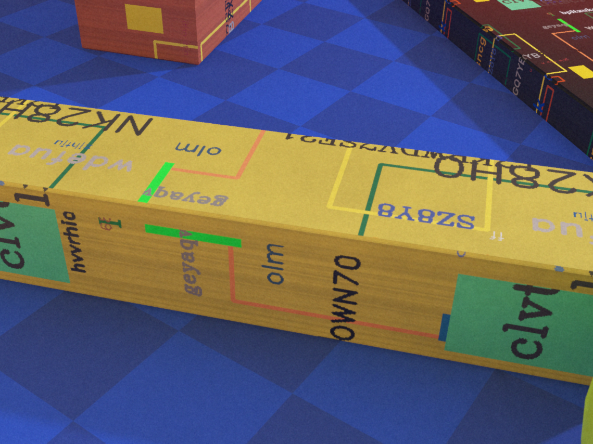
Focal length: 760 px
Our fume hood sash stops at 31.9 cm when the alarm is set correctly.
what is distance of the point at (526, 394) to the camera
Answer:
Roughly 18.9 cm.
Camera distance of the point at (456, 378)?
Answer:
Its depth is about 19.3 cm.
